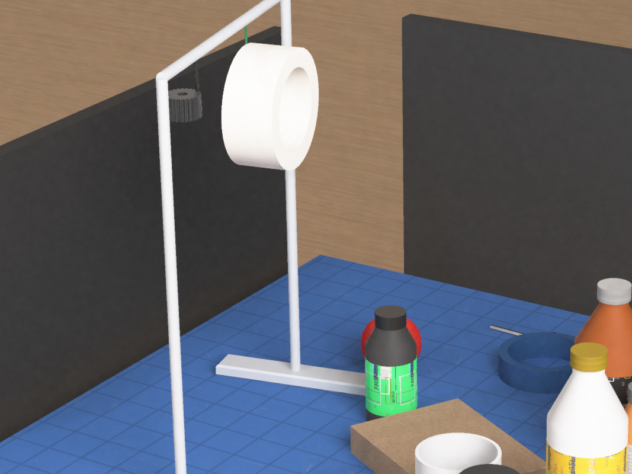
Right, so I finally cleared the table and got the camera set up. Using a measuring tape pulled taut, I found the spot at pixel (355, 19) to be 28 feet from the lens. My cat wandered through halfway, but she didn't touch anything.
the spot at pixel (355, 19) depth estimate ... 28 feet
